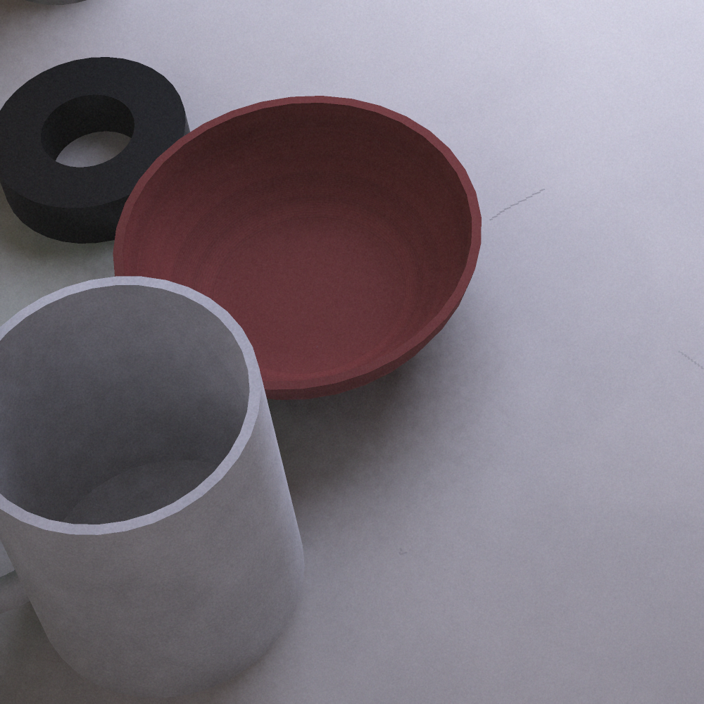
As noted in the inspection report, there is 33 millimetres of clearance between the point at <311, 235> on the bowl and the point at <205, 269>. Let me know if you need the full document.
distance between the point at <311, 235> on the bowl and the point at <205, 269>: 33 millimetres
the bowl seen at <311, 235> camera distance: 610 millimetres
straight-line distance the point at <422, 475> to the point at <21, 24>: 221 millimetres
